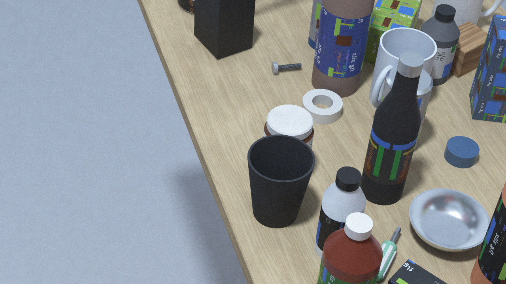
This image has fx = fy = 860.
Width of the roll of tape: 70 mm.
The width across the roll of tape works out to 70 mm.
